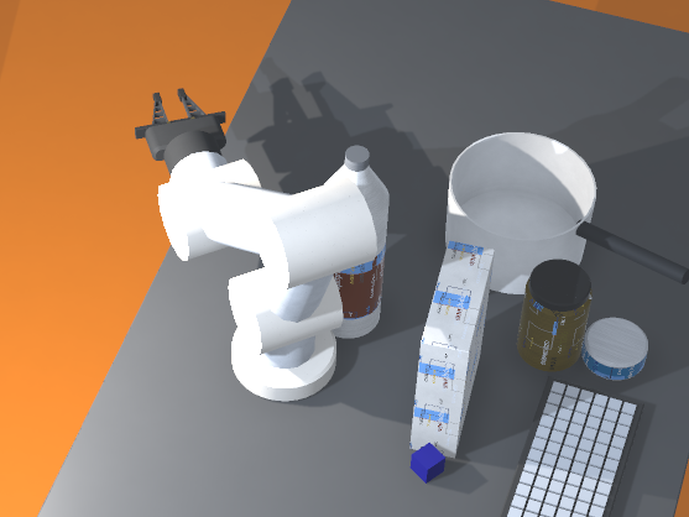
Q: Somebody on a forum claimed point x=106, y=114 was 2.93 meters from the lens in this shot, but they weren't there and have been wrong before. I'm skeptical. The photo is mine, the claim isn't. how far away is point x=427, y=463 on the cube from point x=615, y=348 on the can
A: 0.31 meters.
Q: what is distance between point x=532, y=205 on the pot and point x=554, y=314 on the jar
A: 0.32 meters.
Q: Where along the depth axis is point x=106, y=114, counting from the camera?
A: 3.91 meters.
